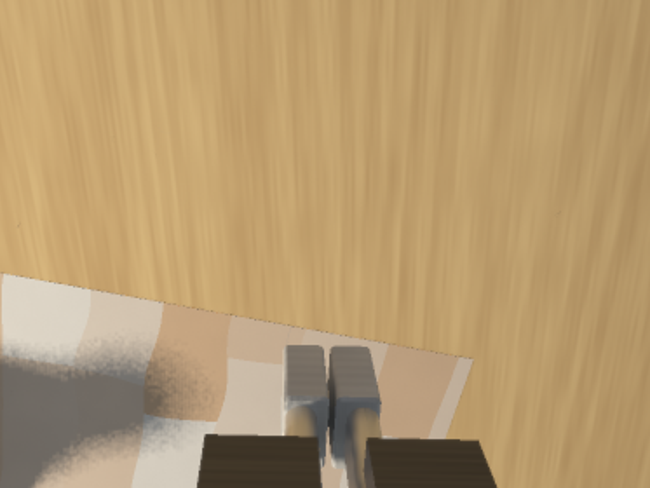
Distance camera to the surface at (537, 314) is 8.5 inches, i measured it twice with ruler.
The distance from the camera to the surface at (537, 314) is 8.5 inches.
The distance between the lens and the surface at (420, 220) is 7.9 inches.
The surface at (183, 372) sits 8.8 inches from the camera.
